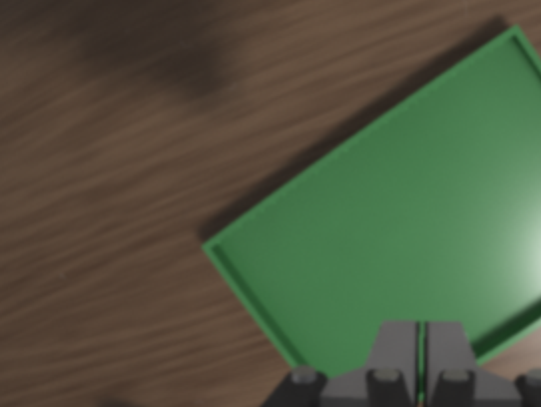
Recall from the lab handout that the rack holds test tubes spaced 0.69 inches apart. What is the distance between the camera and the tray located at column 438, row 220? About 12.1 inches.
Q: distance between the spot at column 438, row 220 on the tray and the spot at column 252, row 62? About 5.2 inches.
